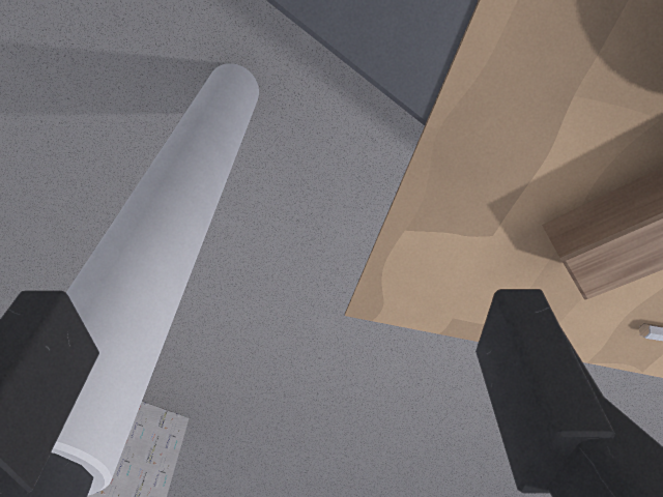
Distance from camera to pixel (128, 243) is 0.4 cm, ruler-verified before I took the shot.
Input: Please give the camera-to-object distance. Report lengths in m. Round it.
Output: I think there's been a mix-up: it looks like 0.4 meters, not 0.4 cm.
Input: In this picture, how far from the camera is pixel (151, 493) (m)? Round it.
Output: About 1.33 meters.
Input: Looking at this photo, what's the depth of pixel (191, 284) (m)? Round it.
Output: About 1.12 meters.
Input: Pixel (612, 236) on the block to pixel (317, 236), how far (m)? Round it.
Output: About 0.87 meters.
